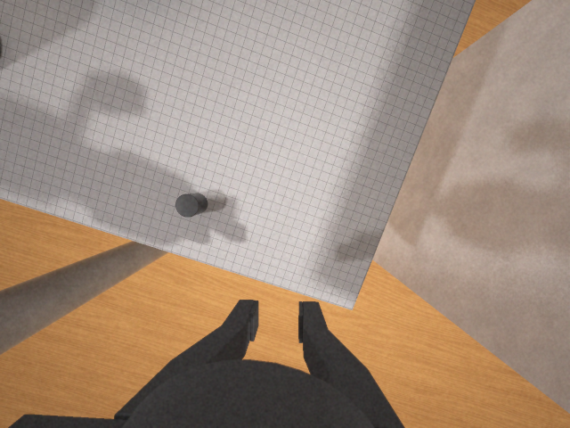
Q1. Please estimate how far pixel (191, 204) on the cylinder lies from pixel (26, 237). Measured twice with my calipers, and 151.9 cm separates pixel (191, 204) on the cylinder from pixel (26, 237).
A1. 151.9 cm.

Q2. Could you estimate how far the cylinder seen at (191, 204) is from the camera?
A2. 19 cm.

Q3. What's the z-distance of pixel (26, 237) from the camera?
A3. 112.4 cm.

